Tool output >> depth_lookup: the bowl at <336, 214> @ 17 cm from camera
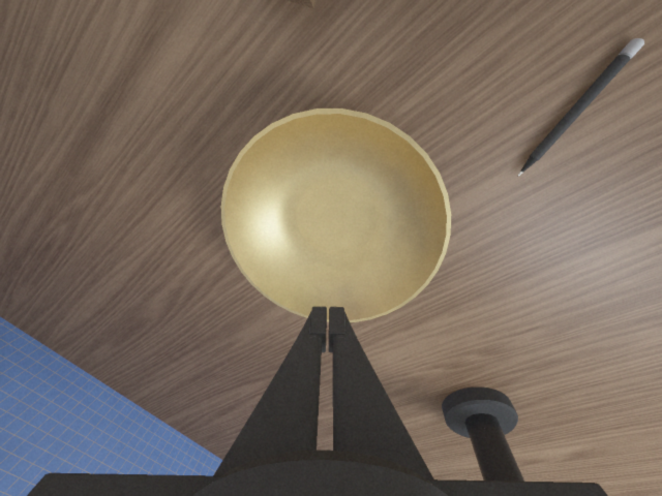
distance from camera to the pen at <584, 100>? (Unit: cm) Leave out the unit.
12.3
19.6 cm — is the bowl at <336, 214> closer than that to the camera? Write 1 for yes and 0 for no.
1
